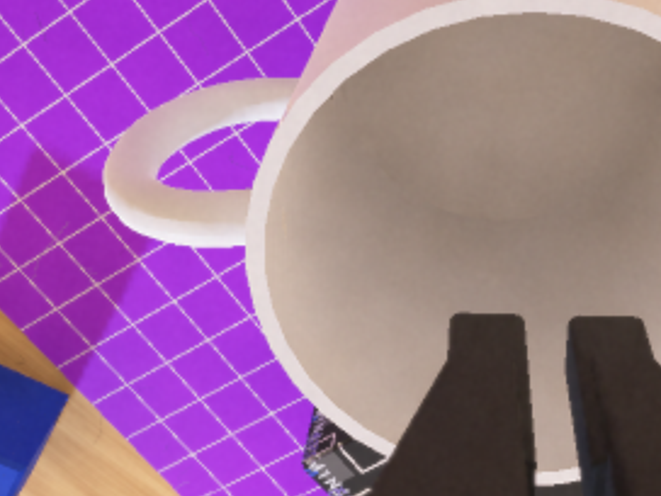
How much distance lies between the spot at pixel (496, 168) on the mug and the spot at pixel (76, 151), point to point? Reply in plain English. ~11.3 centimeters
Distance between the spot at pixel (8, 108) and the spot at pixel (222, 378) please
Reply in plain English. 9.8 centimeters or so.
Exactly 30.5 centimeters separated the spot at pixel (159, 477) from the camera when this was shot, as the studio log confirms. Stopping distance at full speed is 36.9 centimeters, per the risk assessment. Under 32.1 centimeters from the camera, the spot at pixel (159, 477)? yep
